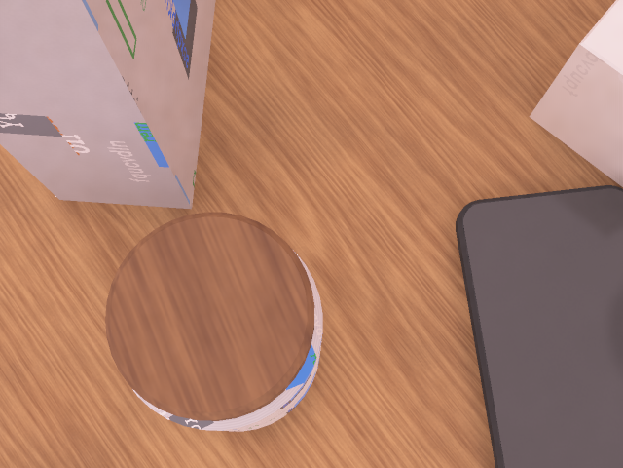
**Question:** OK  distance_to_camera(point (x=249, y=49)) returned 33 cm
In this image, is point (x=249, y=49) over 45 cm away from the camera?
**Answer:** no

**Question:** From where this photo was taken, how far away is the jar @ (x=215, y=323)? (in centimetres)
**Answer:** about 21 cm

